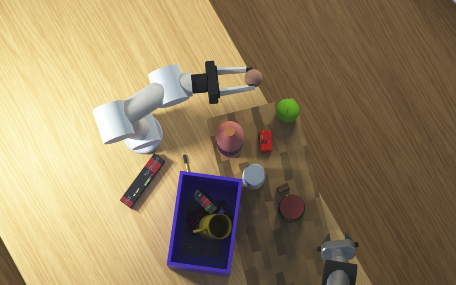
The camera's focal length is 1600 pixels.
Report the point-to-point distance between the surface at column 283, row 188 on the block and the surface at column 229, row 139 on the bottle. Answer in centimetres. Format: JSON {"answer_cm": 33}
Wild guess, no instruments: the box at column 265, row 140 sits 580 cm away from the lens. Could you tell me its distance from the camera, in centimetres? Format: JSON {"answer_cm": 527}
